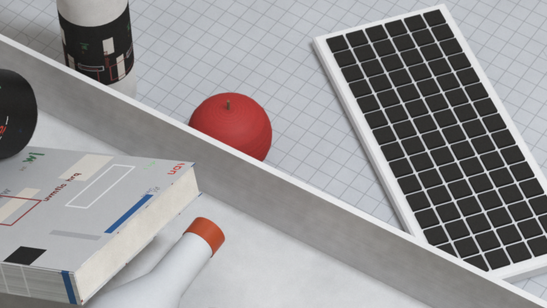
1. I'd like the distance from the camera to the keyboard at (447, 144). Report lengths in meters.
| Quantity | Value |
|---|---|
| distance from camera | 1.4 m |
1.4 m
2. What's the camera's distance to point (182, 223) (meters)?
1.4 m
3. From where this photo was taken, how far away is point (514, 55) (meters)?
1.5 m
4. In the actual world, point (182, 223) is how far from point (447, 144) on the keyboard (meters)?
0.2 m
